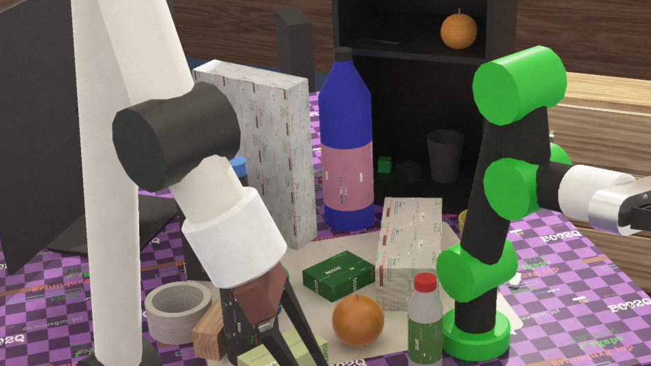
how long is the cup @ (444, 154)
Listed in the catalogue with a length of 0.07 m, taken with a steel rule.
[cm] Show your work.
Actual size = 7.0 cm (as stated)
No estimate is needed, so the answer is 7.0 cm.
